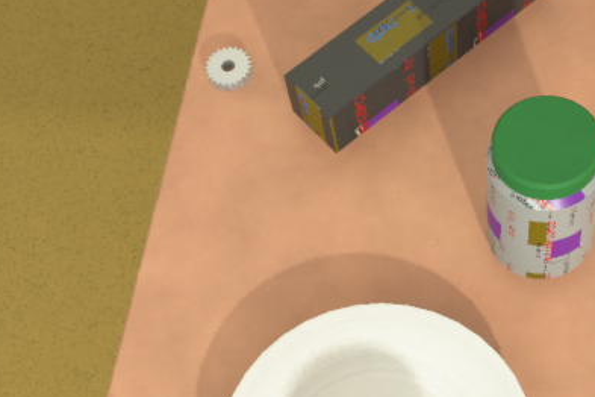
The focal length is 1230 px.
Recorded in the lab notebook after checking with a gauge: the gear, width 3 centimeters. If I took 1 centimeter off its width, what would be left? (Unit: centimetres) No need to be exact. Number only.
2

